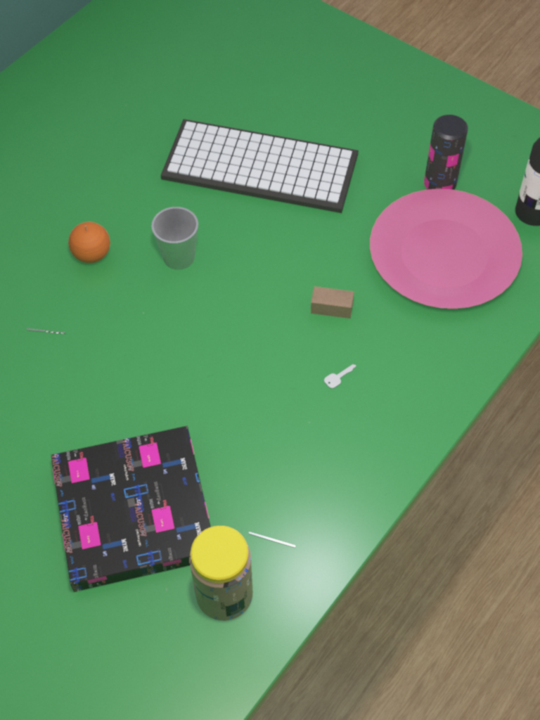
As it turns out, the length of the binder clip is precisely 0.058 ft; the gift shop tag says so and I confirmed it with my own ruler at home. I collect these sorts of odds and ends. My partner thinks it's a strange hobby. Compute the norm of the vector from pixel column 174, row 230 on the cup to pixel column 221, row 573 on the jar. approx. 2 ft
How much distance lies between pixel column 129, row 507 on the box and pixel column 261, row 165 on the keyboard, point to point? approx. 2.1 ft
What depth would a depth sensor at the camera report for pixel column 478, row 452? approx. 8.2 ft
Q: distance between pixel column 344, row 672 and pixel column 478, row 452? approx. 2 ft
